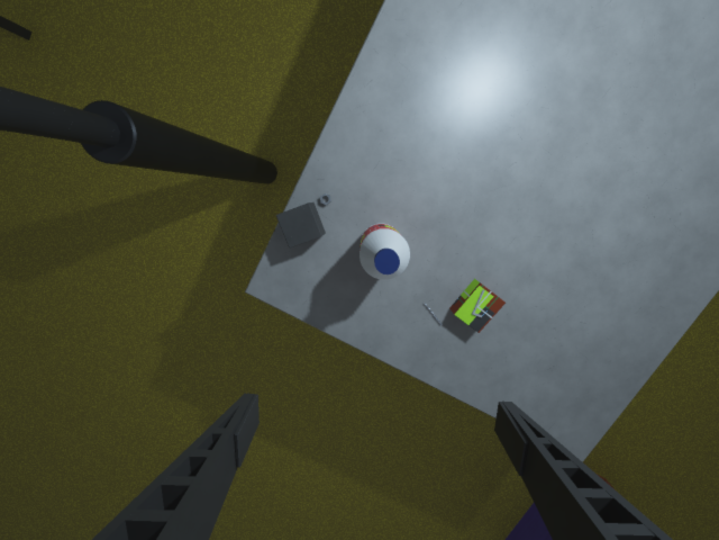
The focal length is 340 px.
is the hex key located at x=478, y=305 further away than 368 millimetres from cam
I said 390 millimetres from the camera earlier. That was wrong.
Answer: Yes.
